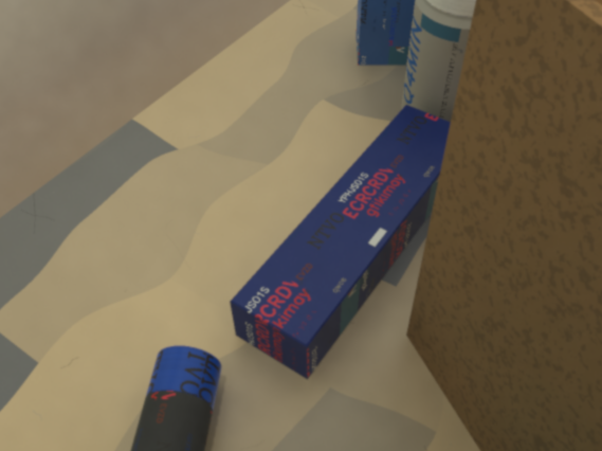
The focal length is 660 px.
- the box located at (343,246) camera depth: 36 cm
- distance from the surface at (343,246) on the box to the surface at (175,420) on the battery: 13 cm
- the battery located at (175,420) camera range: 30 cm
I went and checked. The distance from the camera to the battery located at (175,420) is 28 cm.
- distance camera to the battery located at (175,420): 28 cm
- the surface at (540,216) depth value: 20 cm
